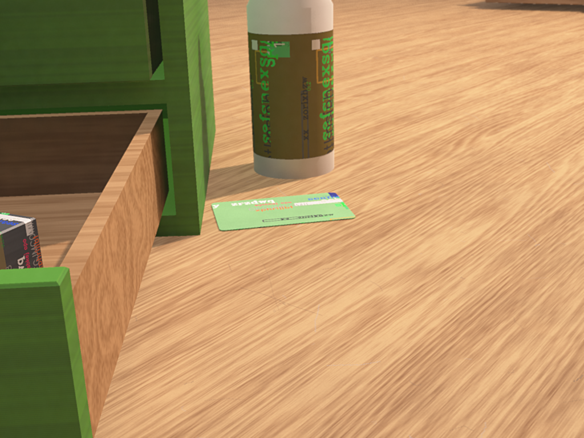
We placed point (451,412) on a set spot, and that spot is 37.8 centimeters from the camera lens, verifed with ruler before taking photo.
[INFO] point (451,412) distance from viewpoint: 37.8 centimeters
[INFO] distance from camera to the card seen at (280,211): 66.7 centimeters
